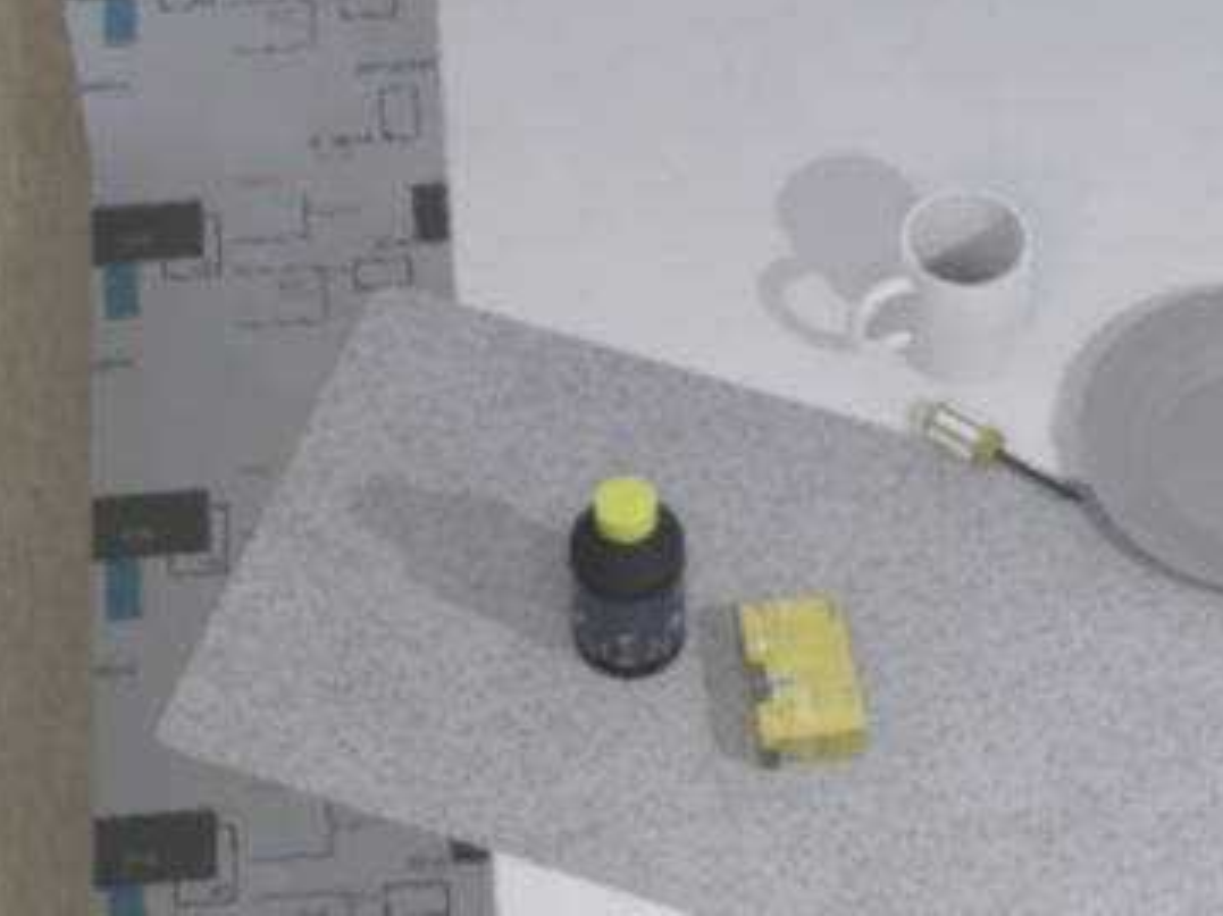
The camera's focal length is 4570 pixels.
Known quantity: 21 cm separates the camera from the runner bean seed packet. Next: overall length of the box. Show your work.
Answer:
Depth ≈ 233.5 cm
Edges: (788, 600), (815, 761)
Span in the image = sqrt((815 - 788)^2 + (761 - 600)^2) = 163 px
True span = depth * span in the image / focal length = 233.5 * 163 / 4570 = 8.3 cm
